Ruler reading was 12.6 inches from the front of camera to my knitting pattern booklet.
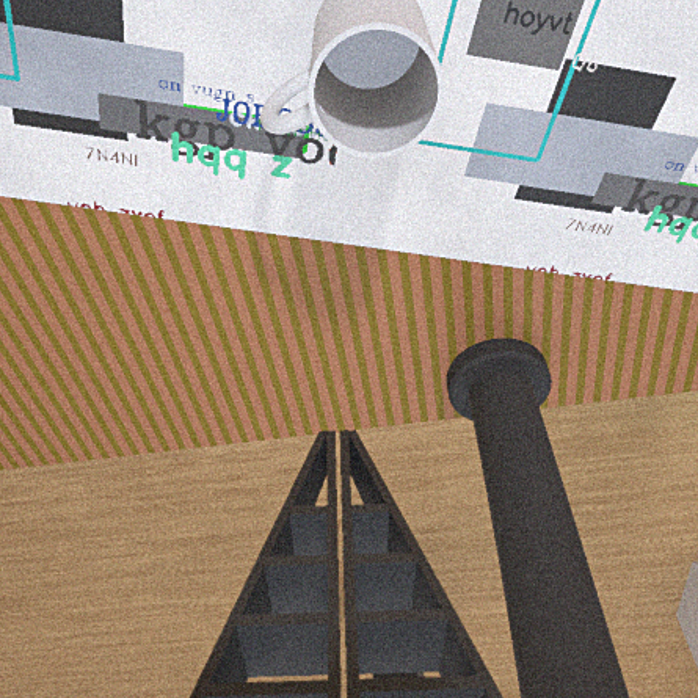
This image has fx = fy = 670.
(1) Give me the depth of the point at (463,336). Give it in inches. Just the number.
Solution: 22.6
